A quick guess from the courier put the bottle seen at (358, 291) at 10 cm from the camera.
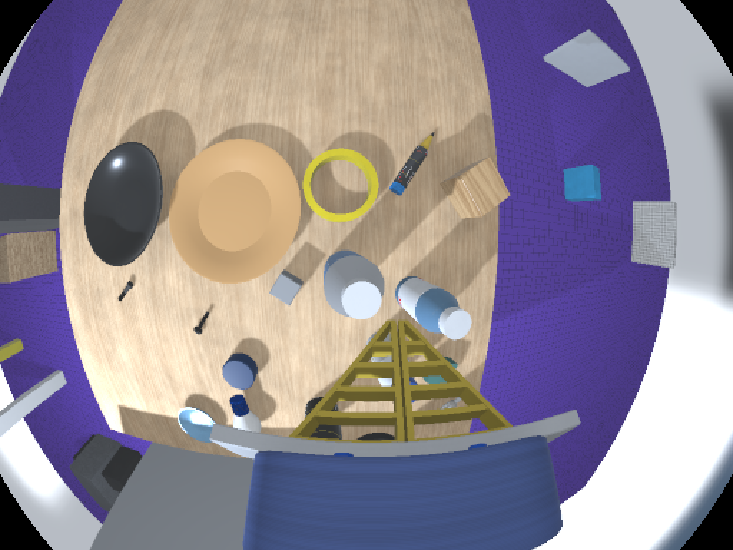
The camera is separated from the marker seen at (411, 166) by 32 cm.
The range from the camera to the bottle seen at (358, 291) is 19 cm.
